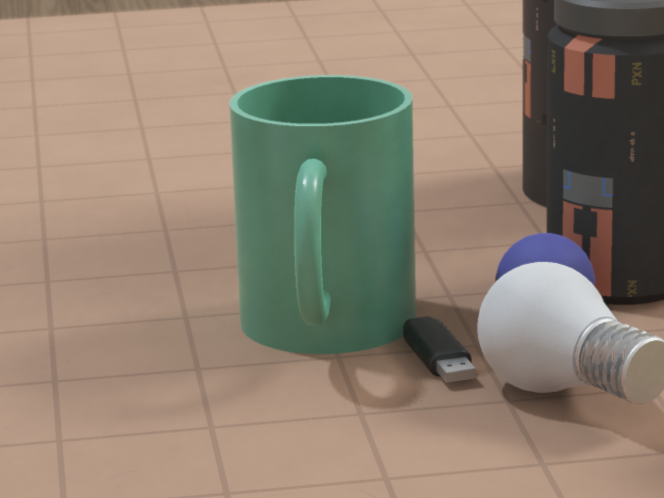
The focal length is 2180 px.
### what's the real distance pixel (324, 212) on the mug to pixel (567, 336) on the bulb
0.113 metres.

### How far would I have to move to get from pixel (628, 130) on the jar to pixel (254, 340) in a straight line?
0.172 metres.

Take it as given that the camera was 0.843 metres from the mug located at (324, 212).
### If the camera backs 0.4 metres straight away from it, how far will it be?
1.243 metres.

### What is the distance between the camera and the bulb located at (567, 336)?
0.788 metres.

